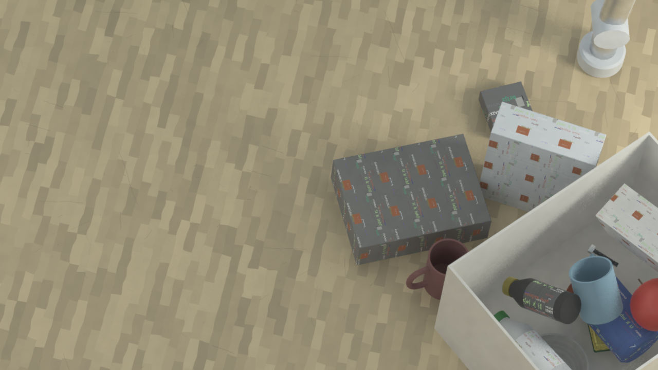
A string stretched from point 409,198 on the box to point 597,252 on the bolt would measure 0.32 meters.
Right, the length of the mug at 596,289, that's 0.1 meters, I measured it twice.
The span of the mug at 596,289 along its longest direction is 0.1 meters.
